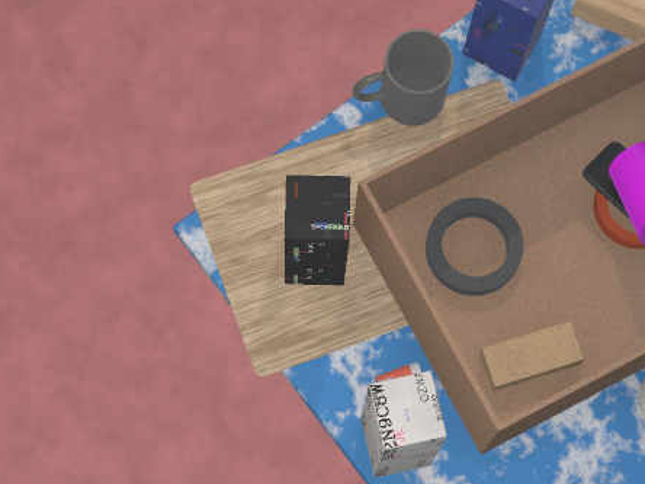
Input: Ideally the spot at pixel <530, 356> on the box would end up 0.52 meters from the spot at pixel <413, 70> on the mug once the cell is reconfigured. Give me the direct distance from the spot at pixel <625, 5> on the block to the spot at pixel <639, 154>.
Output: 0.21 meters.
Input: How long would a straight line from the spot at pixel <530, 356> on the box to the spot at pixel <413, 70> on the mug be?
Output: 0.37 meters.
